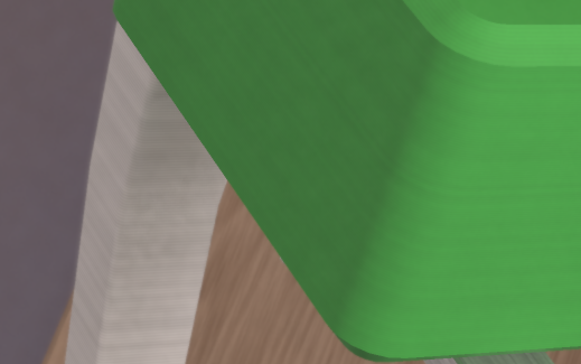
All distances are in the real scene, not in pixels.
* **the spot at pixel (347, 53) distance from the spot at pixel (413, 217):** 0.024 metres.
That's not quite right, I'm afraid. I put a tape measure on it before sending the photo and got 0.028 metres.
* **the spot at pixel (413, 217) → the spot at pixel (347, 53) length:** 0.028 metres.
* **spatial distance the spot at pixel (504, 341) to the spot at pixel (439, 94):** 0.051 metres.
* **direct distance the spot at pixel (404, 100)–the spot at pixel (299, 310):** 0.54 metres.
